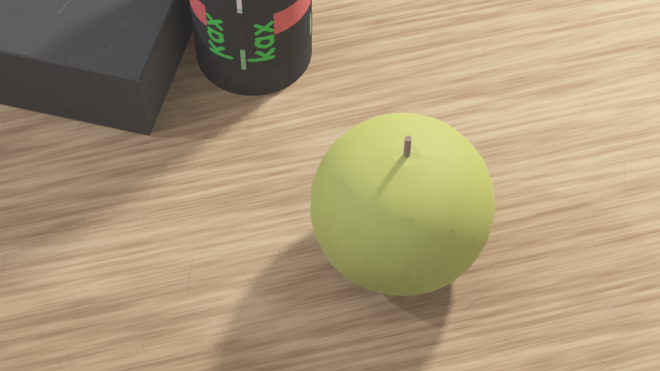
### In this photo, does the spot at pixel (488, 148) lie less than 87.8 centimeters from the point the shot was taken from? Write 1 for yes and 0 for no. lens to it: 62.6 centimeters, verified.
1

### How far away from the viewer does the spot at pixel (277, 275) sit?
The camera is 58.6 centimeters from the spot at pixel (277, 275).

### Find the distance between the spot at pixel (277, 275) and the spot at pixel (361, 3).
Straight line: 16.5 centimeters.

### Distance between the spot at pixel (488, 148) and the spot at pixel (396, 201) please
11.2 centimeters

